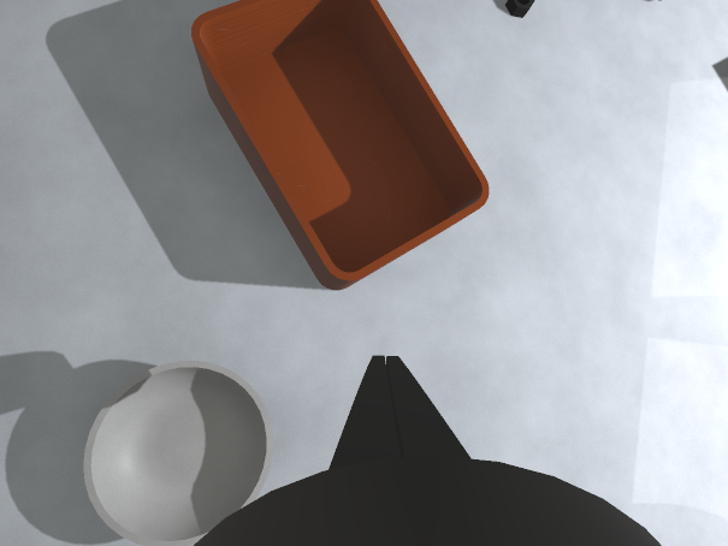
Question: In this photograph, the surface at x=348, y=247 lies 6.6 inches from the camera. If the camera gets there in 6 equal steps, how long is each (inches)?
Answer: Going by the figure you gave, it's 1.1 inches.

